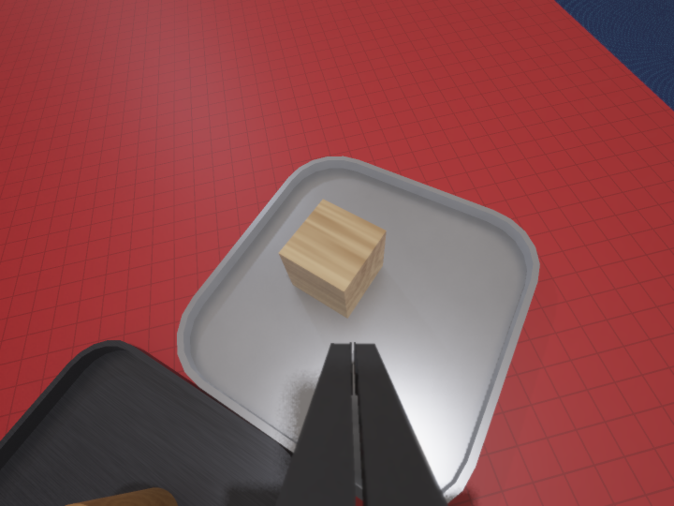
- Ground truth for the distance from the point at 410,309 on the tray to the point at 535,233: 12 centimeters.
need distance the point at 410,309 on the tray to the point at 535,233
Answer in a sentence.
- It's 12 centimeters.
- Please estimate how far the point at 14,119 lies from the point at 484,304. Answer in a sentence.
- I get 51.6 centimeters.
